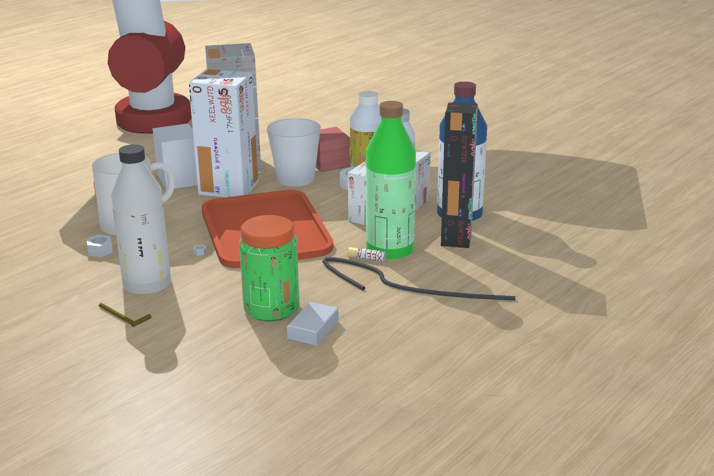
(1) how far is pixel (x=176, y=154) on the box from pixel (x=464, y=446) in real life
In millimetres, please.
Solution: 739 millimeters
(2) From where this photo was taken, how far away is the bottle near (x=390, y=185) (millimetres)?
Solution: 1295 millimeters
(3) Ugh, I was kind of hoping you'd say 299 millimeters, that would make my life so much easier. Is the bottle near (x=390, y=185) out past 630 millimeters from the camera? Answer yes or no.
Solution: yes
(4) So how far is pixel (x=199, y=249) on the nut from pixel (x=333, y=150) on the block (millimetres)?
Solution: 341 millimeters
